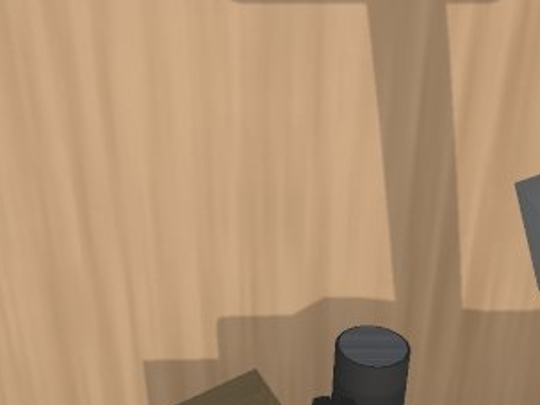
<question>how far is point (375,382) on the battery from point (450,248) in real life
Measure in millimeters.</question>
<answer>approx 42 millimetres</answer>
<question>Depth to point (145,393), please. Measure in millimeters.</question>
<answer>That's 202 millimetres.</answer>
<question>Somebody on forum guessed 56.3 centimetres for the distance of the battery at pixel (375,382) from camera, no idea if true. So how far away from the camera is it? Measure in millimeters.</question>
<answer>Around 175 millimetres.</answer>
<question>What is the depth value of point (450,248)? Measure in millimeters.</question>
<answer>About 183 millimetres.</answer>
